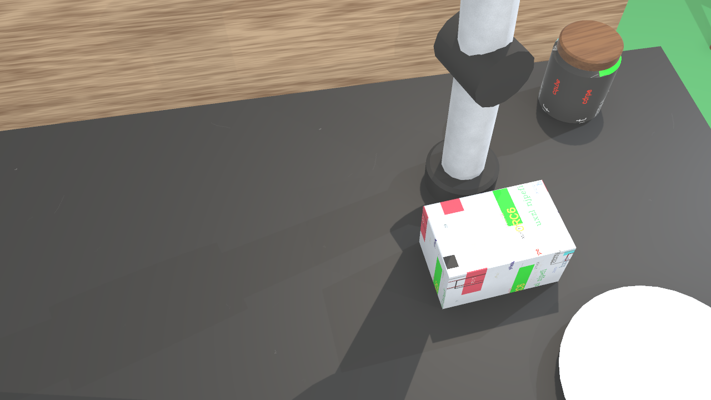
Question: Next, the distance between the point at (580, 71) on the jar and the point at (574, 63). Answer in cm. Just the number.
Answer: 1.2

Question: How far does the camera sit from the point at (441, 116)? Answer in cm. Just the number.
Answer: 76.4

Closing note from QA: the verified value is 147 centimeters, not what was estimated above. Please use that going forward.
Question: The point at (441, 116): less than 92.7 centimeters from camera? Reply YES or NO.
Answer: NO.

